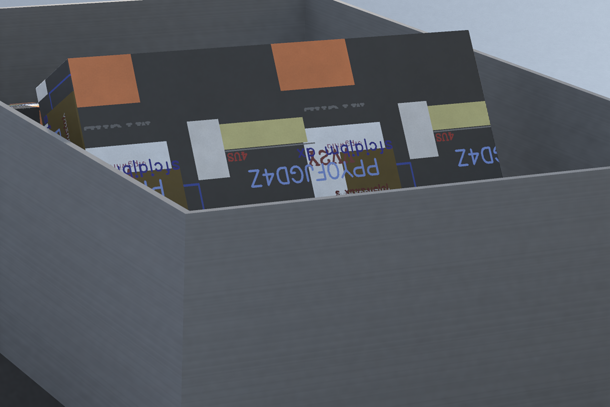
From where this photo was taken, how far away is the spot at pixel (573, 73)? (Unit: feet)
18.2 feet

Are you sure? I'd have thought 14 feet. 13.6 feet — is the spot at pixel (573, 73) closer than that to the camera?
No

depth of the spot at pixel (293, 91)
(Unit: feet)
5.2 feet

